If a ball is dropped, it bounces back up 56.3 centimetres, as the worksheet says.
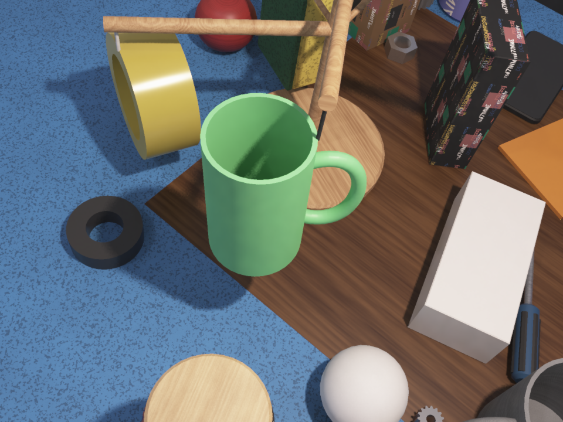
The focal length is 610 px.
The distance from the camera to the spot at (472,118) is 56.9 centimetres.
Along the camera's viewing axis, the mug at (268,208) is 35 centimetres out.
